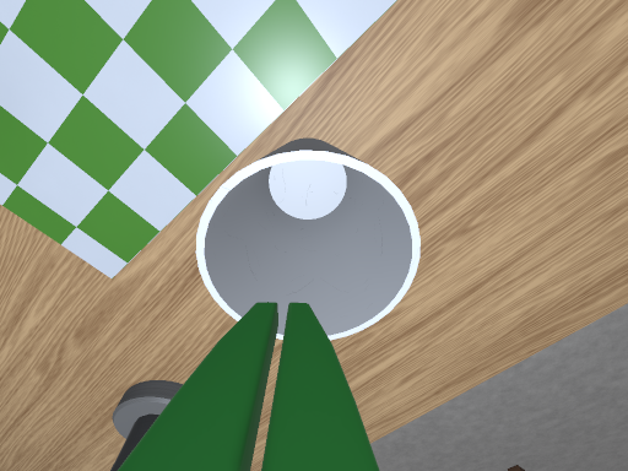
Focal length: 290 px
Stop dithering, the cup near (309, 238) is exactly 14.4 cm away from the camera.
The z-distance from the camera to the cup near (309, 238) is 14.4 cm.
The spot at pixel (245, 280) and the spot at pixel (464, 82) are 13 cm apart.
